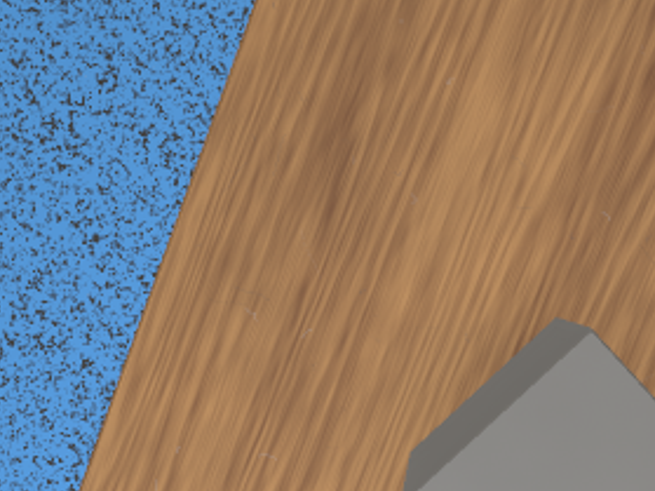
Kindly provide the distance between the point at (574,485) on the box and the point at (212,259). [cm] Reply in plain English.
roughly 18.1 cm
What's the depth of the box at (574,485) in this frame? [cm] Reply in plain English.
About 24.5 cm.
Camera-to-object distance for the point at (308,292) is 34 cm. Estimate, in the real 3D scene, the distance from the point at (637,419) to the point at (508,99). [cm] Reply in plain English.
I get 14.9 cm.
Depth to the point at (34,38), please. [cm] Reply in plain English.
It's 122.7 cm away.
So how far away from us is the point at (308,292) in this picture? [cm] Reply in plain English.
According to the information above, 34 cm.
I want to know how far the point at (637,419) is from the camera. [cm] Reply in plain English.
Depth: 24 cm.
